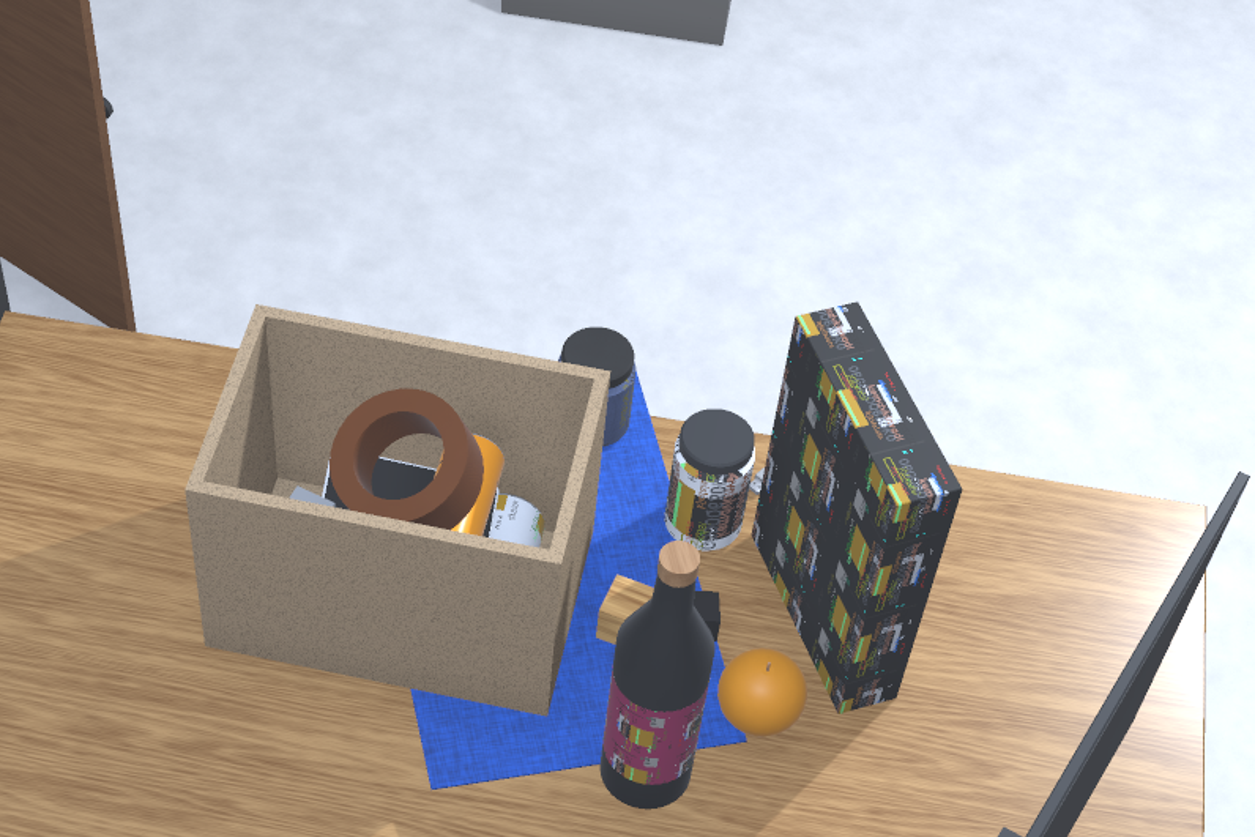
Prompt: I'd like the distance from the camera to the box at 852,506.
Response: around 1.83 m

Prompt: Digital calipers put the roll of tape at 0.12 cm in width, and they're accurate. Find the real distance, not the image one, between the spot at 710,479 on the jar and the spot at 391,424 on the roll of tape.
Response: around 0.29 m

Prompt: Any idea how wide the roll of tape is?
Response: About 0.12 m, going by the photo. Is 0.12 cm a typo?

